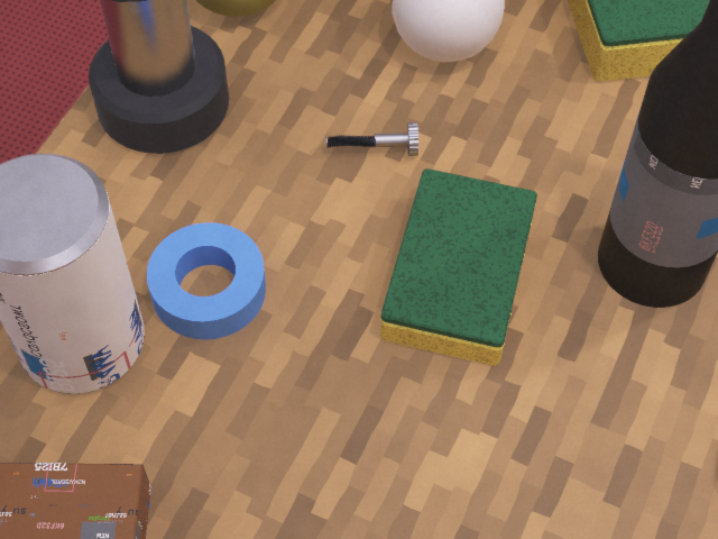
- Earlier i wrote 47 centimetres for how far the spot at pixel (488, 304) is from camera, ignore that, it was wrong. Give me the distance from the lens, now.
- 63.8 centimetres.
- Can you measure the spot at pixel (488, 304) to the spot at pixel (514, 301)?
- 3.6 centimetres.
